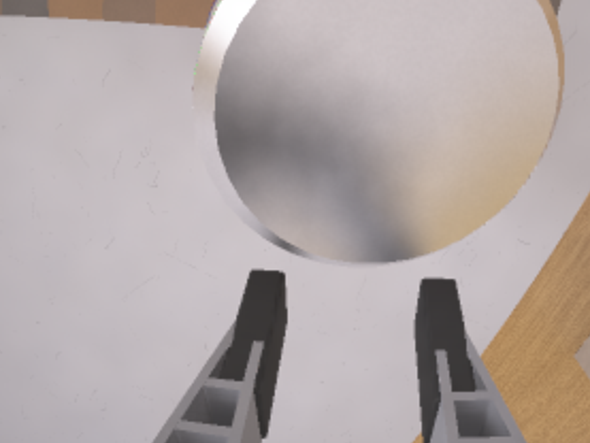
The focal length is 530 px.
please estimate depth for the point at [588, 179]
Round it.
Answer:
24 cm
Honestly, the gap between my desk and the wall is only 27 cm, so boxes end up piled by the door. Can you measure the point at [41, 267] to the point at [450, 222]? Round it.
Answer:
20 cm
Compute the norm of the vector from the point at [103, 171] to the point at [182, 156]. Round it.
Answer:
3 cm
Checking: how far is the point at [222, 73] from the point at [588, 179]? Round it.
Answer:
23 cm
